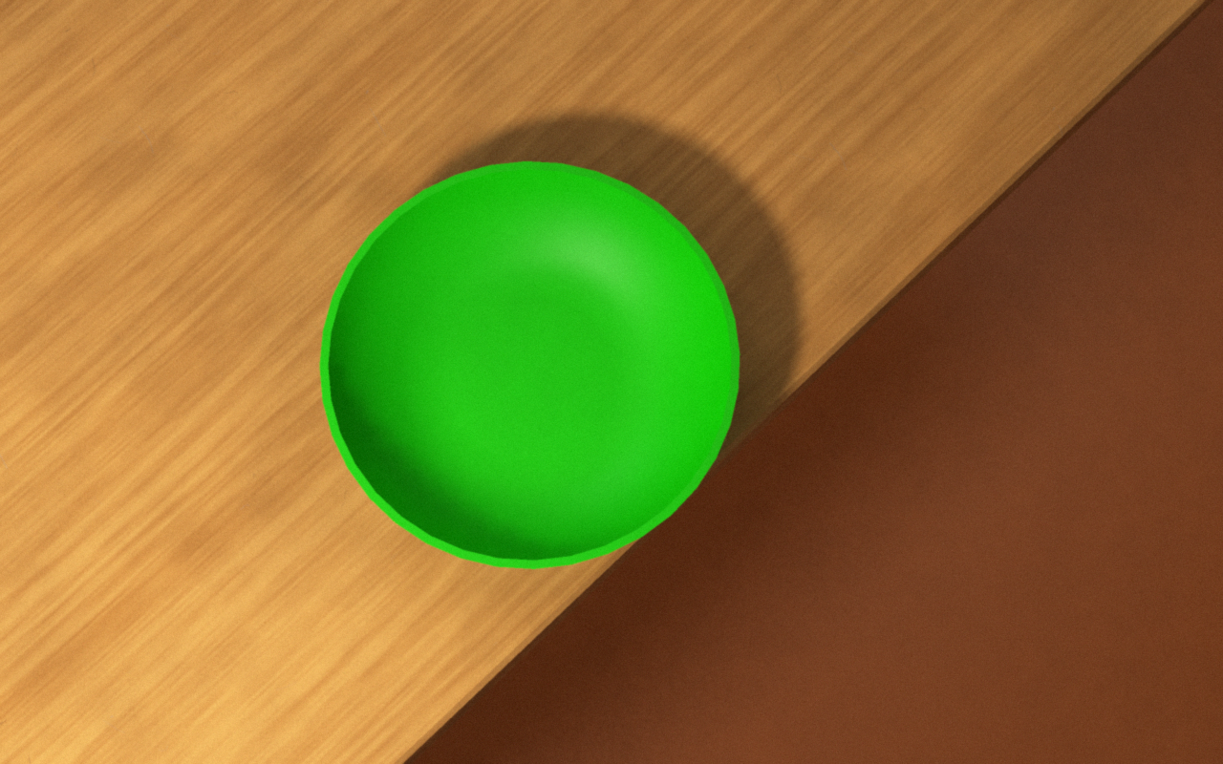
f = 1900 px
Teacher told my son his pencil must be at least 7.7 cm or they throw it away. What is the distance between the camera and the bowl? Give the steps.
True span: about 14.5 cm
Edges: (383, 511), (676, 218)
Apparent span = sqrt((676 - 383)^2 + (511 - 218)^2) = 414 px
Distance from the camera = focal length * true span / apparent span = 1900 * 14.5 / 414 = 66.5 cm
